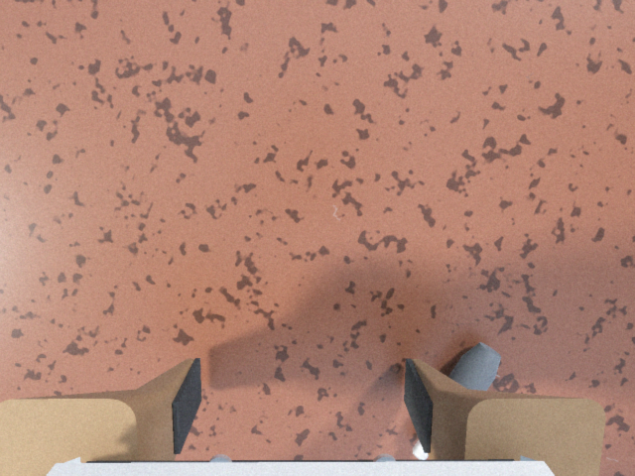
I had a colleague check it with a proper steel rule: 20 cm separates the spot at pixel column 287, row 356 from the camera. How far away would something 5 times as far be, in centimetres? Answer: 100 centimetres
